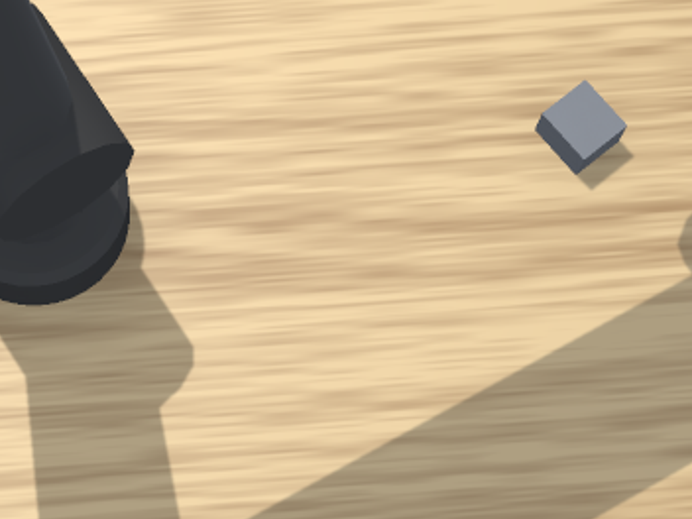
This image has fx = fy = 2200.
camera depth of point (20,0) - 67 cm
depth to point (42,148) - 76 cm
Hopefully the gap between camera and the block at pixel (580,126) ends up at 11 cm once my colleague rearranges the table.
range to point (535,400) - 89 cm
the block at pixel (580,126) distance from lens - 91 cm
